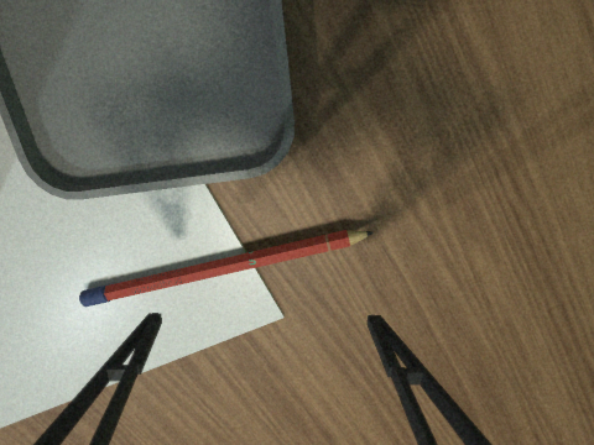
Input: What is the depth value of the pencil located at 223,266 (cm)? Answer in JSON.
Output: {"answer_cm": 17.2}
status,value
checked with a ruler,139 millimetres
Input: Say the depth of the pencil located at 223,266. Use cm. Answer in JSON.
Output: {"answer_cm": 13.9}
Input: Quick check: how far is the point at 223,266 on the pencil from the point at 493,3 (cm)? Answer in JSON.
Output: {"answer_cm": 12.2}
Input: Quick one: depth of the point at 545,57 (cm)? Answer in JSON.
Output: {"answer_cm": 12.4}
